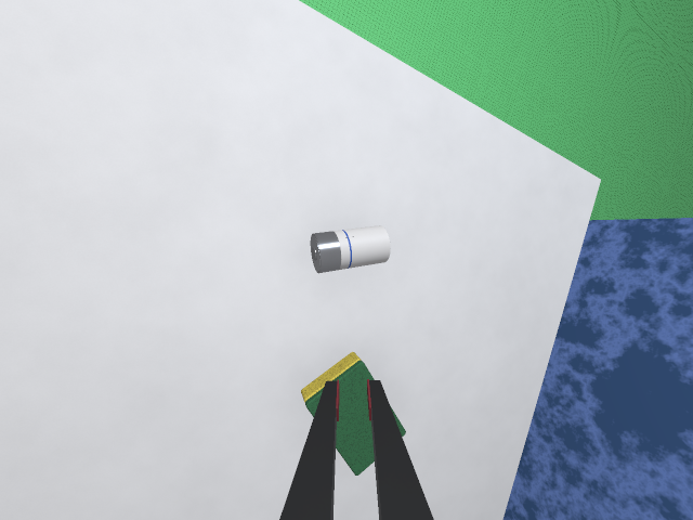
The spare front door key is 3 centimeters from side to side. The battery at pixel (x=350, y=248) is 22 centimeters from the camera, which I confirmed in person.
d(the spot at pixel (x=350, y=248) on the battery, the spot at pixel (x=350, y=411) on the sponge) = 14 centimeters
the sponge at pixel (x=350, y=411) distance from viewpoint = 24 centimeters
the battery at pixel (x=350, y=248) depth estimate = 22 centimeters
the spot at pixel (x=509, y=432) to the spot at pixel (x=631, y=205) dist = 185 centimeters
